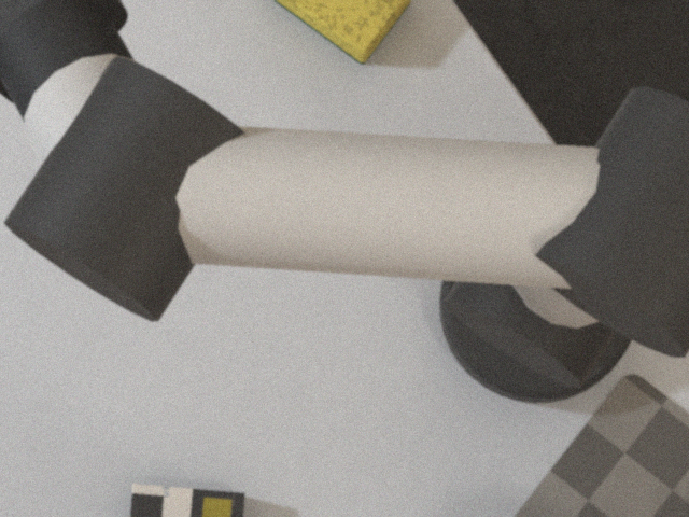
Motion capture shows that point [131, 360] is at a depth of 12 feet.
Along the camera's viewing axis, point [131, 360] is 12 feet out.
